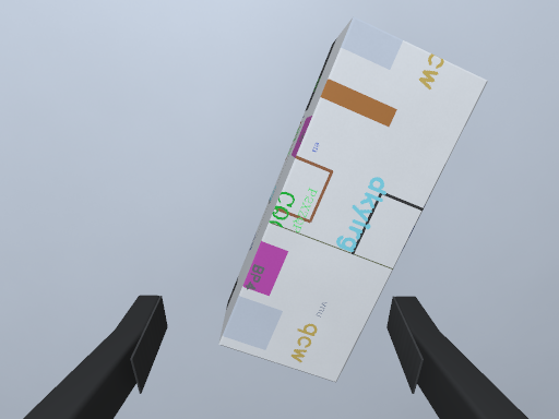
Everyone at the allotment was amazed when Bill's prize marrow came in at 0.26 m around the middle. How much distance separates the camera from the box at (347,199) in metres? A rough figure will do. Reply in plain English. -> It's 0.13 m away.
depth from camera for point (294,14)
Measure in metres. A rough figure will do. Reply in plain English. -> Point (294,14) sits about 0.15 m away.
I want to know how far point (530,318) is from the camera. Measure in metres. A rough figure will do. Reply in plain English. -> About 0.19 m from the camera.
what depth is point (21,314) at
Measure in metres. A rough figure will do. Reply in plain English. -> 0.17 m from the camera.
